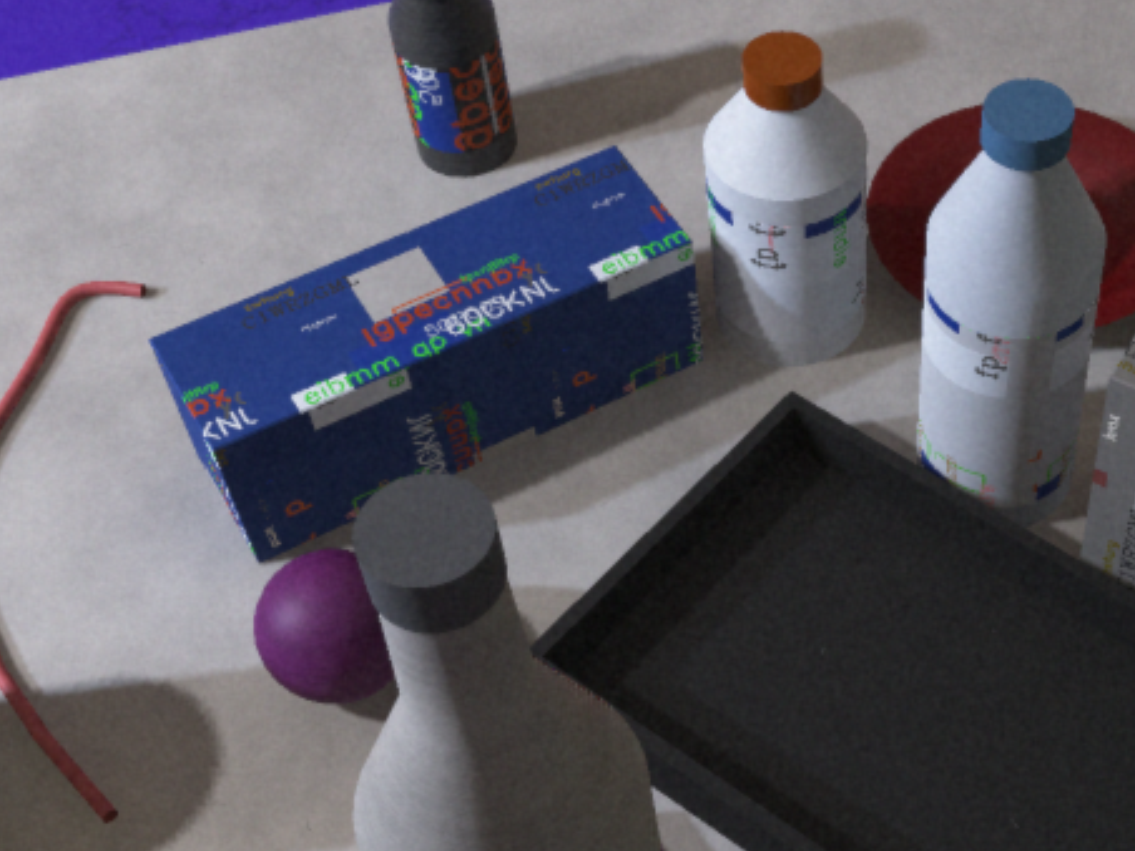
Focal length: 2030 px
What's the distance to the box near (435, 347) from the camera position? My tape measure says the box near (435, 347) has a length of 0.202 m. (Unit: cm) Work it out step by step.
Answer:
True size ≈ 20.2 cm (from the question)
Opposite edges: (199, 453), (684, 233)
Size in the image = √((684 − 199)² + (453 − 233)²) = 533 px
Distance = focal length × true size ÷ size in the image = 2030 × 20.2 ÷ 533 = 76.9 cm
